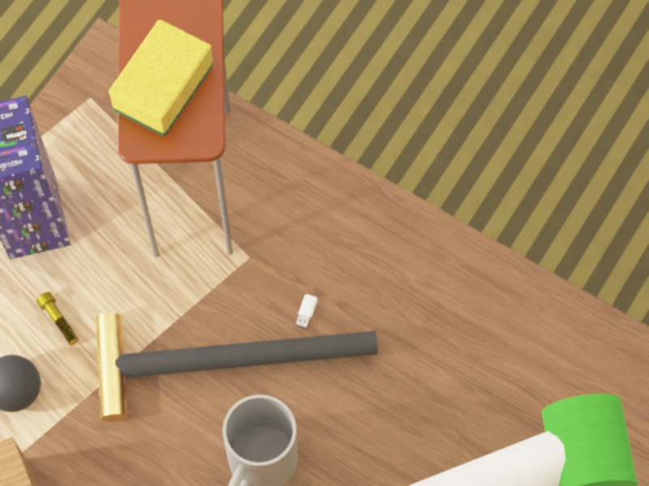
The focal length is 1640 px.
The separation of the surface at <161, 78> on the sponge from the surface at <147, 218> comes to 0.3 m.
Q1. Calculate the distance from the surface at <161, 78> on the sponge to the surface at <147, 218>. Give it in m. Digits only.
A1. 0.3

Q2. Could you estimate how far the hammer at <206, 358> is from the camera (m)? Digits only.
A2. 2.33

